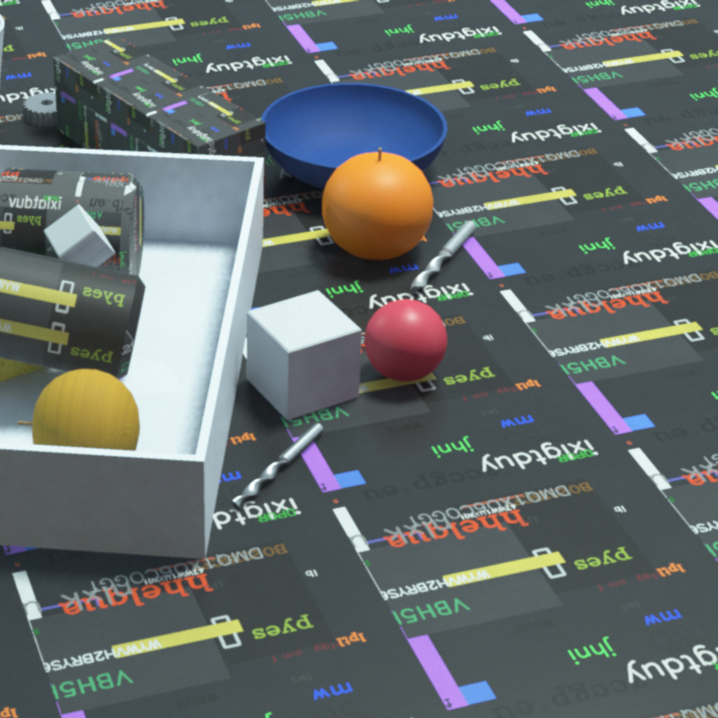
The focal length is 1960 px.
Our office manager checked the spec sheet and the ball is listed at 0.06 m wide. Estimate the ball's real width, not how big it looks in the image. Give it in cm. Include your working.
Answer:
Physical size ≈ 6.0 cm (from the question)
Answer: 6.0 cm
